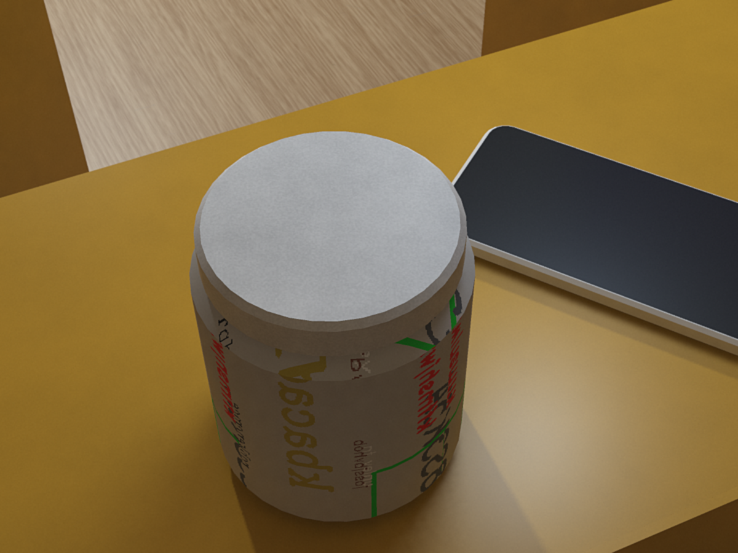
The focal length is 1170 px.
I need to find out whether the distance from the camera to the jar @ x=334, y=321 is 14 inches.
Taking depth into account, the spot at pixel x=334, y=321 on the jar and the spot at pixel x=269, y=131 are 9 inches apart.
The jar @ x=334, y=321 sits 12 inches from the camera.
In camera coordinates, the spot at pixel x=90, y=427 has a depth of 17 inches.
